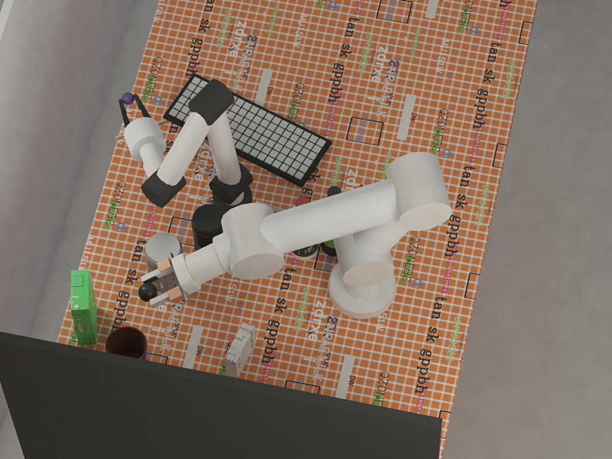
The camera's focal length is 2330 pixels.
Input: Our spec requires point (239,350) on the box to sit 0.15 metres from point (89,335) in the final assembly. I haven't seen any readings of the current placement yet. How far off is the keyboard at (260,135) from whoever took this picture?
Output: around 5.14 metres
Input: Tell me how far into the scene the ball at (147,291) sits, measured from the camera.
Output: around 4.76 metres
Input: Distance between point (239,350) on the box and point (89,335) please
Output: around 0.32 metres
